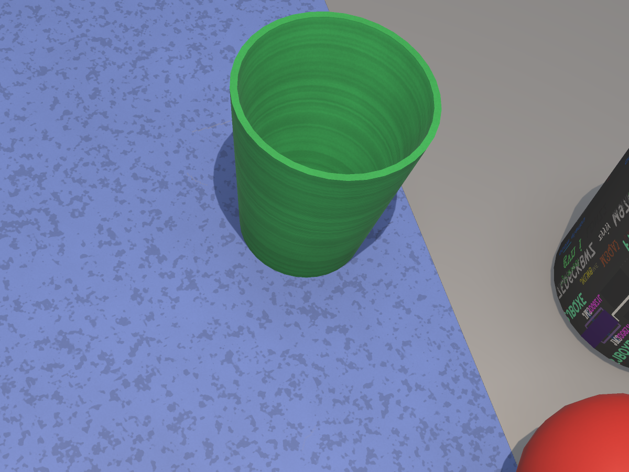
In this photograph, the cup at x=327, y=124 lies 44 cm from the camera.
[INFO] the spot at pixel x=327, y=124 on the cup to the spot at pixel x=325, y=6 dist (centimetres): 11.4
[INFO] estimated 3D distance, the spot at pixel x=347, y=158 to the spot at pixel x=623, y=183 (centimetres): 12.3
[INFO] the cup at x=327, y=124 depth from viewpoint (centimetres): 44
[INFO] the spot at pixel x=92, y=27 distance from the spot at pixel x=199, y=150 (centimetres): 9
